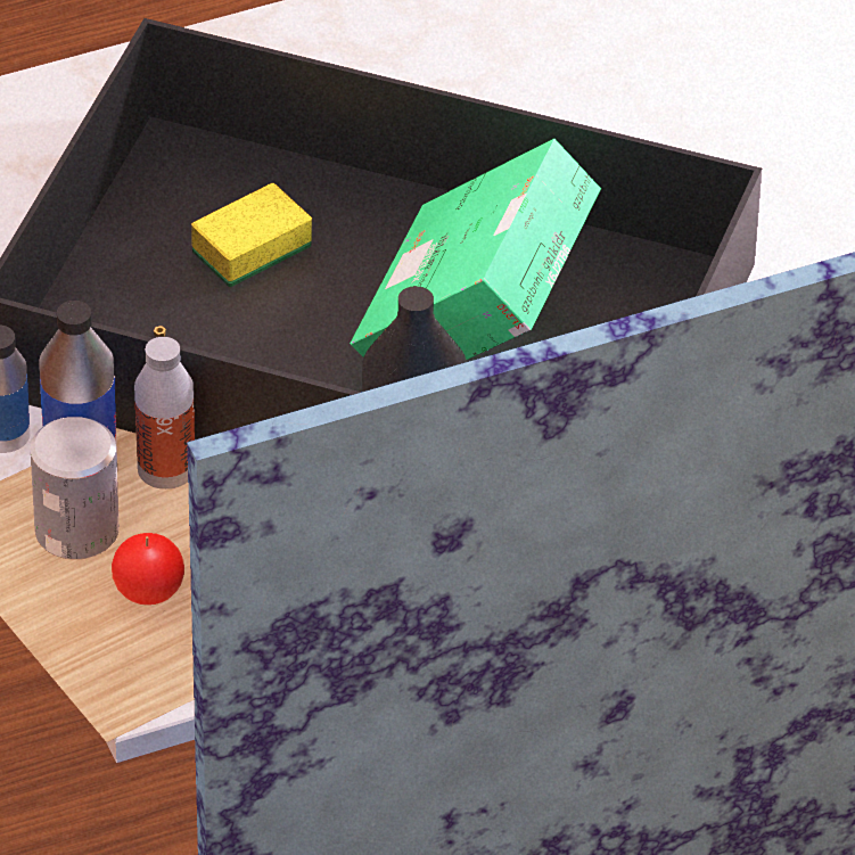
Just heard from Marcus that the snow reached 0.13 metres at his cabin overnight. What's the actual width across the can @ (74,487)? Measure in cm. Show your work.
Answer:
Distance from the camera ≈ 455.8 cm
Opposite edges: (32, 490), (116, 486)
Apparent size = √((116 − 32)² + (490 − 486)²) = 84 px
Focal length ≈ 5290 px
Real size = distance from the camera × apparent size ÷ focal length = 455.8 × 84 ÷ 5290 = 7.2 cm
